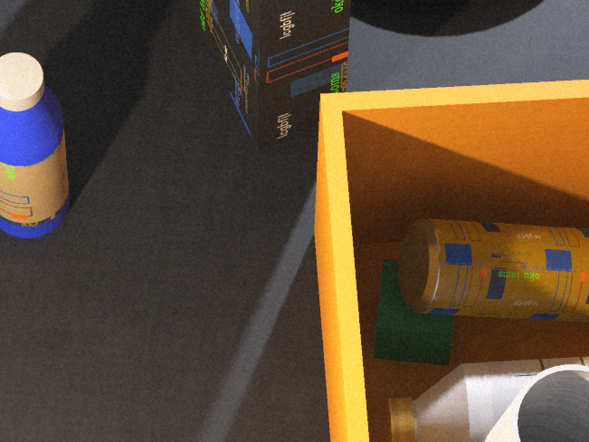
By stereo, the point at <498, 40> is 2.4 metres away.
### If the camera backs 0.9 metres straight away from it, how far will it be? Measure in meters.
3.3

